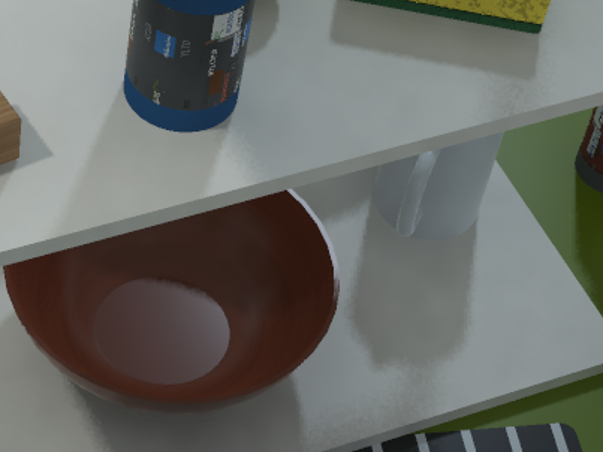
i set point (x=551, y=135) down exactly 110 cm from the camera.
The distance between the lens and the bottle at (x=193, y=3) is 73 cm.
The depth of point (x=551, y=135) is 110 cm.
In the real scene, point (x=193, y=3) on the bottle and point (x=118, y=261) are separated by 27 cm, point to point.
